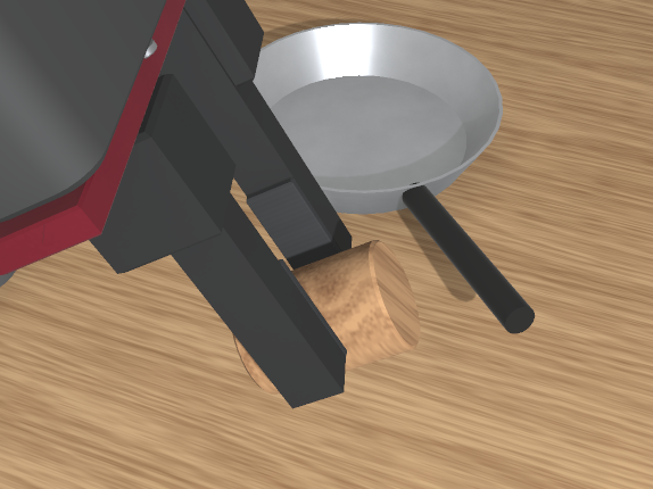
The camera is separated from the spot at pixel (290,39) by 929mm.
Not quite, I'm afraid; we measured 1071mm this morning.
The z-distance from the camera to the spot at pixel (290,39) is 1071mm.
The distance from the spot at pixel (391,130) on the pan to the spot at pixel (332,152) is 70mm.
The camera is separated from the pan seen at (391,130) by 1030mm.
